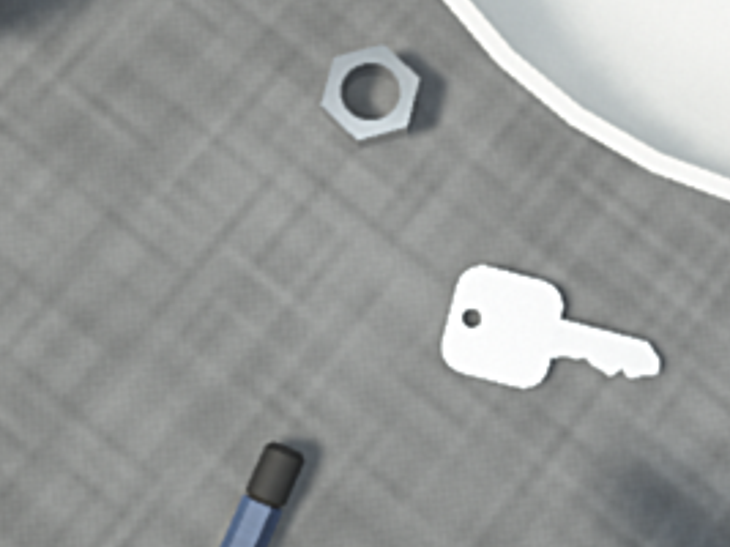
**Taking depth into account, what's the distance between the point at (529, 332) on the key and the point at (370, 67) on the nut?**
Close to 2.2 inches.

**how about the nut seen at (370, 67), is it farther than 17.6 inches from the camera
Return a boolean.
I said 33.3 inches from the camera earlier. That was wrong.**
False

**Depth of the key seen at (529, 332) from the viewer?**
The camera is 8.6 inches from the key seen at (529, 332).

